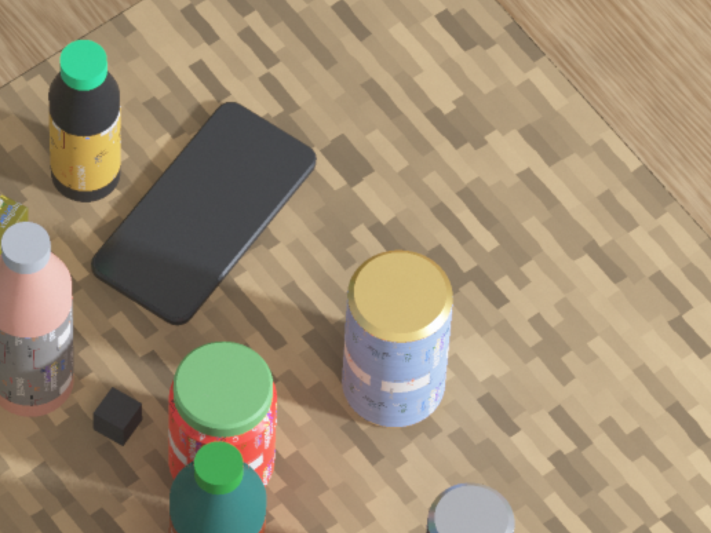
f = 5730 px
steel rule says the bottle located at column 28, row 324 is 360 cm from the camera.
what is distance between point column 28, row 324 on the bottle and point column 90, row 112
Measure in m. 0.17 m
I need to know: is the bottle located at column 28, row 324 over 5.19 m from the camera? nope
